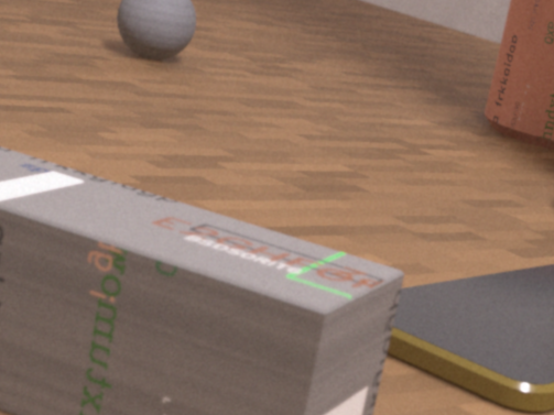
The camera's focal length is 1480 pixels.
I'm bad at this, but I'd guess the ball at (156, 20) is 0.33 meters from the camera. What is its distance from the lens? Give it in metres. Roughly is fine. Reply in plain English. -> That's 0.79 meters.
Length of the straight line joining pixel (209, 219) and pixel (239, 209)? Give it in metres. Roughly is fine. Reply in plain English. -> approx 0.2 meters
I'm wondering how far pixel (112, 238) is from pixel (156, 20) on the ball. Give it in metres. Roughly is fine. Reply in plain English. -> It's about 0.5 meters.
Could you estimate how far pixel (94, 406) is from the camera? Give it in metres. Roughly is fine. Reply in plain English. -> Depth: 0.3 meters.
